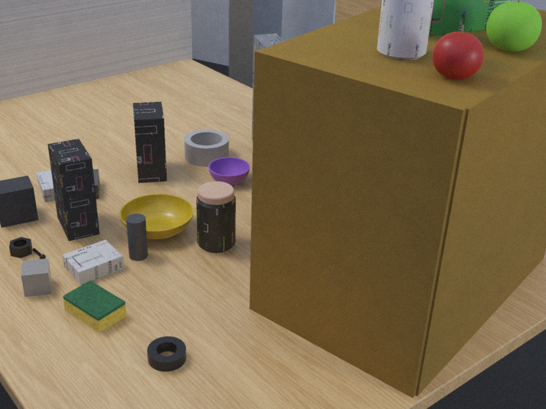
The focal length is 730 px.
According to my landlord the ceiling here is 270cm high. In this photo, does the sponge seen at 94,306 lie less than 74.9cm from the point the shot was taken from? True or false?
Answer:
false
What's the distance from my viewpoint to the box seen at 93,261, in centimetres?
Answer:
130.1cm or so.
